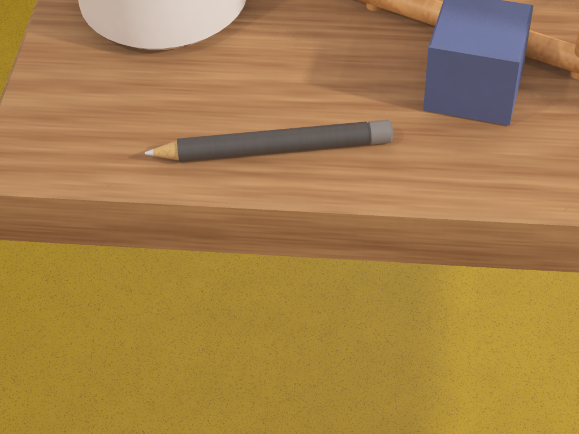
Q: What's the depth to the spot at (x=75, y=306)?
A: That's 144.2 cm.
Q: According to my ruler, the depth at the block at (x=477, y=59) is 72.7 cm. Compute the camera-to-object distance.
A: 72.7 cm.
